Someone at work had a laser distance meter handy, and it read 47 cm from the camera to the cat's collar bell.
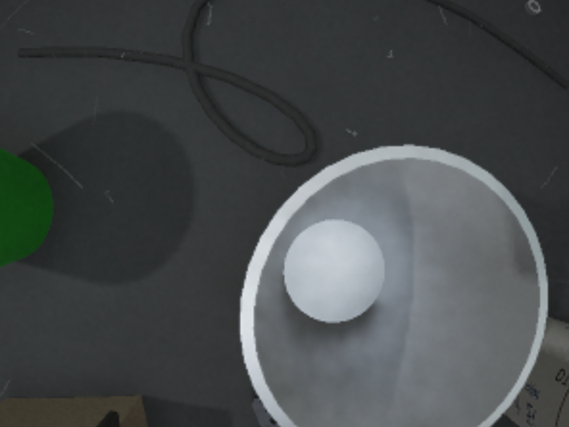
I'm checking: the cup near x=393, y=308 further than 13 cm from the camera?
Yes.

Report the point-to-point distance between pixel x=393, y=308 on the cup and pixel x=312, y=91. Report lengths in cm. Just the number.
11.7

